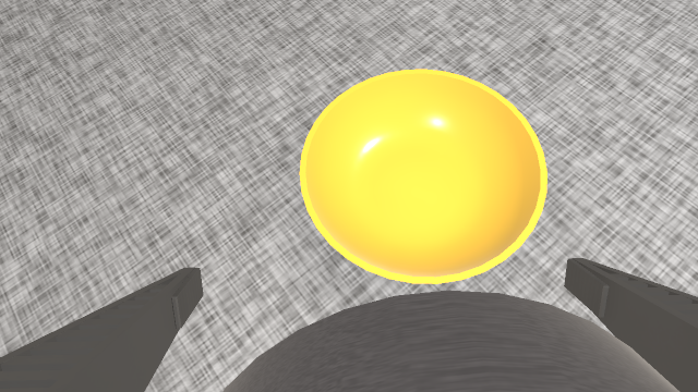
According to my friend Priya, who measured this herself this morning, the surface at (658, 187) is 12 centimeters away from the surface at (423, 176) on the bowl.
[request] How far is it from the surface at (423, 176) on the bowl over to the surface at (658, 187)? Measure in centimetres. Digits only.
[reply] 12
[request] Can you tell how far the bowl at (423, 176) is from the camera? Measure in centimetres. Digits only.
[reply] 21.9
